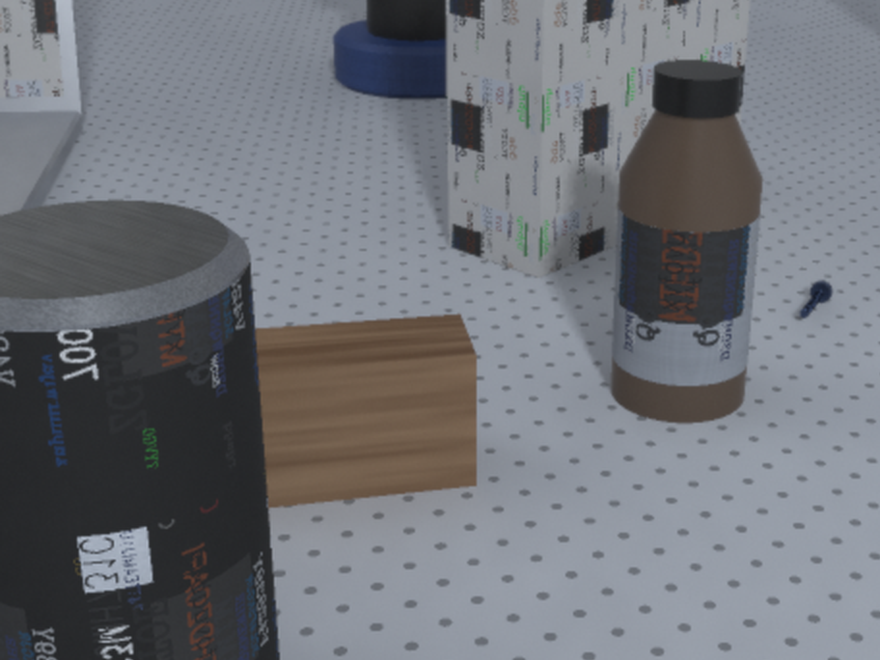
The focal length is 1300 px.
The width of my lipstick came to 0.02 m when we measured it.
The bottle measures 0.05 m across.
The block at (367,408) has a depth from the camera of 0.4 m.
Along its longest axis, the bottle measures 0.13 m.
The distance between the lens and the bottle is 0.44 m.
